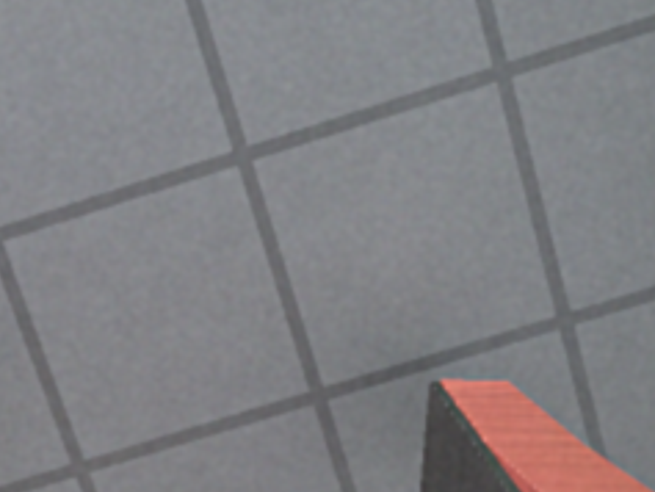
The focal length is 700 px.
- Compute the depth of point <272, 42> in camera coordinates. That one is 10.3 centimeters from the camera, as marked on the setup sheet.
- The camera is 10.3 centimeters from point <272, 42>.
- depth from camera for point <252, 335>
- 11.2 centimeters from the camera.
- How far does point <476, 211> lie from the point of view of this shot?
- The depth is 11.4 centimeters.
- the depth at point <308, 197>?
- That's 10.9 centimeters.
